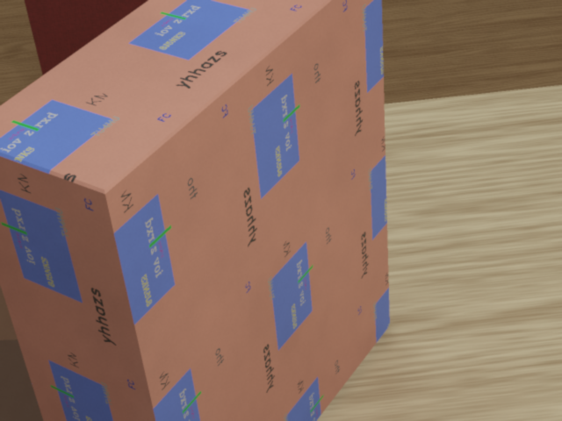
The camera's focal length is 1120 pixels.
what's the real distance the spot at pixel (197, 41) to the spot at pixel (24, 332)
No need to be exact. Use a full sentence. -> As the crow flies, the spot at pixel (197, 41) to the spot at pixel (24, 332) is 12cm.
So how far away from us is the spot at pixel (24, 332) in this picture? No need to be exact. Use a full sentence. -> The camera is separated from the spot at pixel (24, 332) by 39cm.
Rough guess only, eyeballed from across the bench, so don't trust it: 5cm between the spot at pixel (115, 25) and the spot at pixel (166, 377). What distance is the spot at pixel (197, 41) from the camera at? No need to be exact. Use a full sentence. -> The z-distance from the camera to the spot at pixel (197, 41) is 38cm.
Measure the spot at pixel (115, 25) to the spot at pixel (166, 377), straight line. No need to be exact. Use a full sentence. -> The straight-line distance between the spot at pixel (115, 25) and the spot at pixel (166, 377) is 12cm.
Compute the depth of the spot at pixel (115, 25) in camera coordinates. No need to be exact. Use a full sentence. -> Along the camera's viewing axis, the spot at pixel (115, 25) is 39cm out.
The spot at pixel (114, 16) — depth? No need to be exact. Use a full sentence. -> Relative to the camera, the spot at pixel (114, 16) sits at a depth of 192cm.
